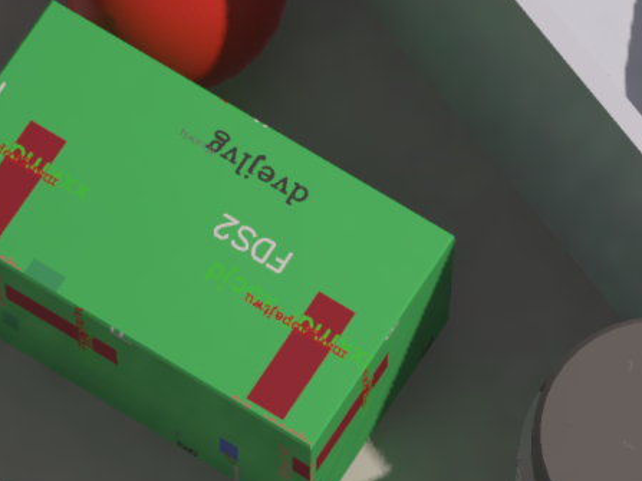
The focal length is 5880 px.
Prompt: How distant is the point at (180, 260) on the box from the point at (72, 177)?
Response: 0.04 m

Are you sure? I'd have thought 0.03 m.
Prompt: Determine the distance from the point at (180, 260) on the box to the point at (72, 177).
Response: 0.04 m

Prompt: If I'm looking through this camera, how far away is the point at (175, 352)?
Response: 1.6 m

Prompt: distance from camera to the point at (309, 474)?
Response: 1.61 m

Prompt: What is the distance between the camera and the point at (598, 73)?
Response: 1.57 m

